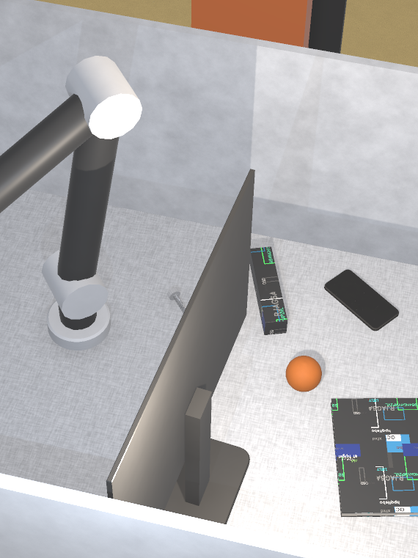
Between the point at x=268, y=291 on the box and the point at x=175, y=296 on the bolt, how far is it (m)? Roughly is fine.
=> 0.2 m
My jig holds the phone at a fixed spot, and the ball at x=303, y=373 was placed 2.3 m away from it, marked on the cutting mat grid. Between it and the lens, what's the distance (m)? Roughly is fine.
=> 2.3 m
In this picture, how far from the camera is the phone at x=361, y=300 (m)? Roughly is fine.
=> 2.5 m
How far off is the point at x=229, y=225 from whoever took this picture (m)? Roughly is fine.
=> 1.9 m
